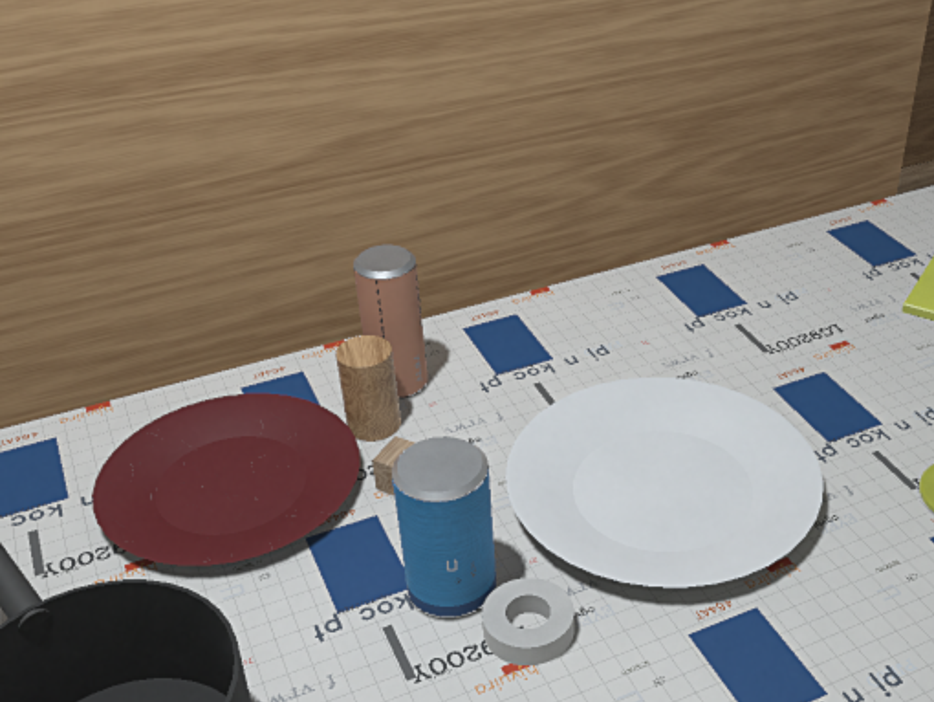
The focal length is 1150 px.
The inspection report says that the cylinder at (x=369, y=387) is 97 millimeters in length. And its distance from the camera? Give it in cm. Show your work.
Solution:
Actual size ≈ 9.7 cm (given)
Opposite edges: (361, 336), (376, 441)
Size in pixels = √((376 - 361)² + (441 - 336)²) = 106 px
Distance = focal length × actual size / size in pixels = 1150 × 9.7 / 106 = 105.2 cm
